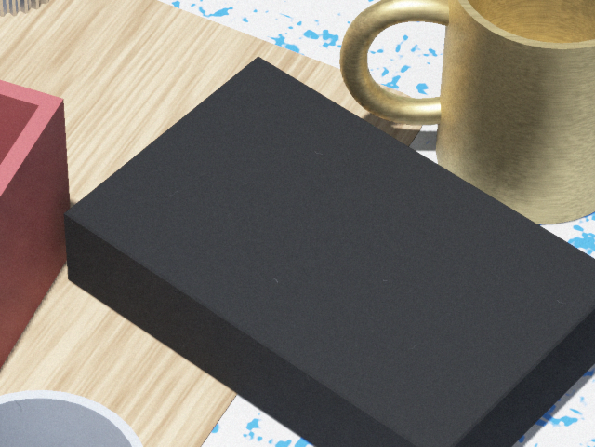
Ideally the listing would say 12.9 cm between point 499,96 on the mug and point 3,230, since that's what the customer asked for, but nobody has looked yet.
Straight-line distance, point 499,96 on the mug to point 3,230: 17.7 cm.
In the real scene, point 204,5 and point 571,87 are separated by 18.3 cm, point to point.
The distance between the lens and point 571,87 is 92.1 cm.
